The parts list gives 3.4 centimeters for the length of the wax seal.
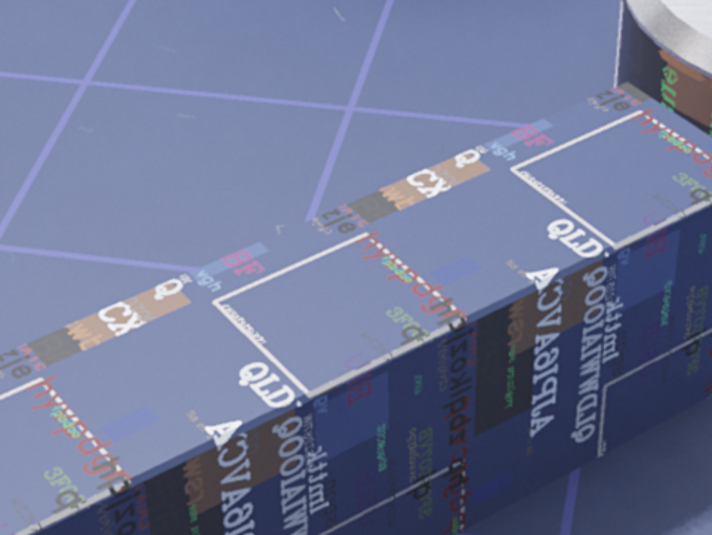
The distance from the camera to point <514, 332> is 28.1 centimeters.
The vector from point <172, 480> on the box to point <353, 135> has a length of 14.9 centimeters.
